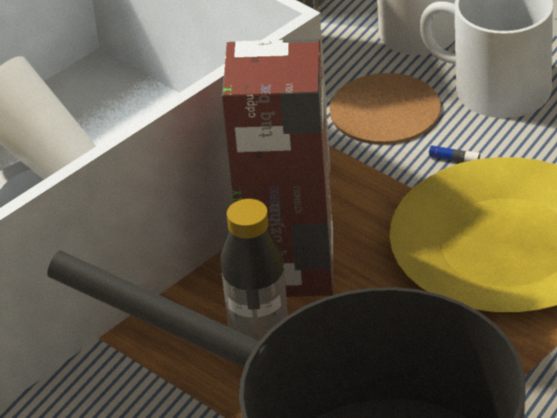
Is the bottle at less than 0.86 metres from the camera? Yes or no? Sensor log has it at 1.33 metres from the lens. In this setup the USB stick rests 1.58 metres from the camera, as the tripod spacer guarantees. no
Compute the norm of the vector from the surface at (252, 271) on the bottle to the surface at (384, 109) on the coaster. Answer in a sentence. A string stretched from the surface at (252, 271) on the bottle to the surface at (384, 109) on the coaster would measure 0.29 metres.
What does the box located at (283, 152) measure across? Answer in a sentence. The physical width of the box located at (283, 152) comes out to 0.06 metres.
